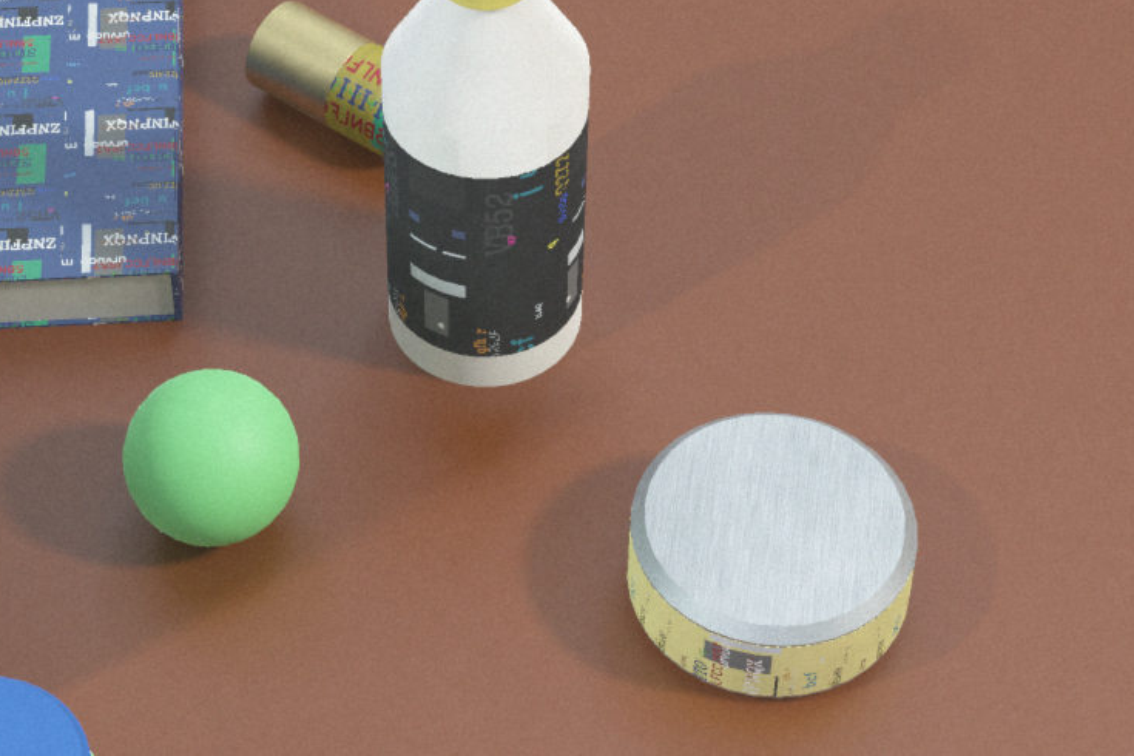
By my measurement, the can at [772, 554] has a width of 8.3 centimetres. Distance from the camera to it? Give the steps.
True span = 8.3 cm (from the question)
Endpoints: (630, 544), (913, 566)
Apparent span = √((913 − 630)² + (566 − 544)²) = 284 px
Focal length ≈ 3230 px
Depth = focal length × true span / apparent span = 3230 × 8.3 / 284 = 94.4 cm
